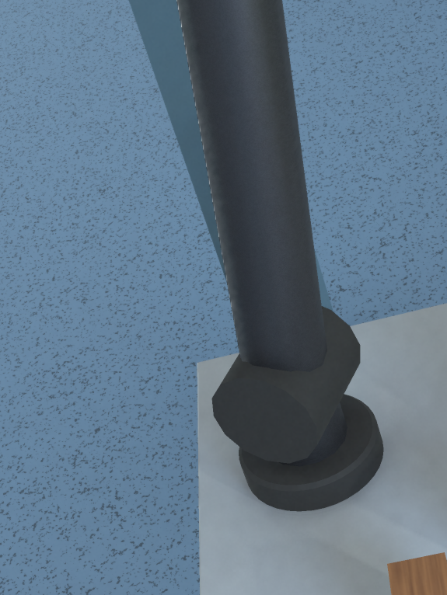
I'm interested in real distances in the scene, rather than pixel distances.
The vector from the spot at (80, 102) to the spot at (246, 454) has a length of 10 ft.
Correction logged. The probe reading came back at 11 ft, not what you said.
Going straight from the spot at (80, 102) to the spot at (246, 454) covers 11 ft.
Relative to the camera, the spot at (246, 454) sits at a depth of 5.2 ft.
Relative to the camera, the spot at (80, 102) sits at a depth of 15.8 ft.
